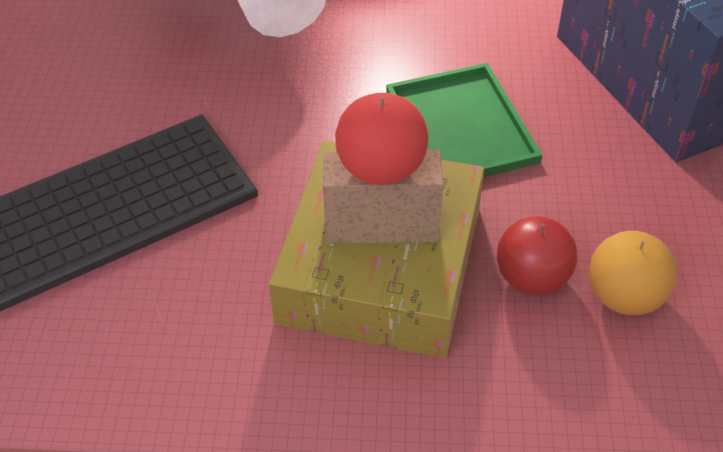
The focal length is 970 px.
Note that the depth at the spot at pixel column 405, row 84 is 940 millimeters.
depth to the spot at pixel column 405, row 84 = 940 millimeters
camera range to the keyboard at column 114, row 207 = 838 millimeters
